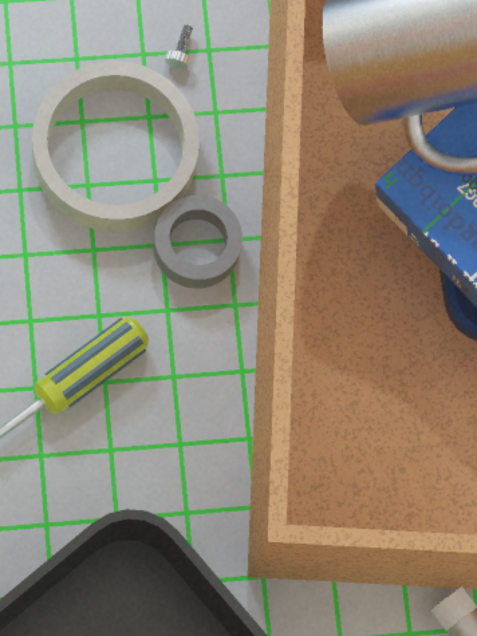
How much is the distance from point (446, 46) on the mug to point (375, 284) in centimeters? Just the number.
18.1

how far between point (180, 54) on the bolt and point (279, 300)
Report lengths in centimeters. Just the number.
20.6

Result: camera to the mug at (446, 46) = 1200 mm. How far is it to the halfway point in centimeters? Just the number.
60

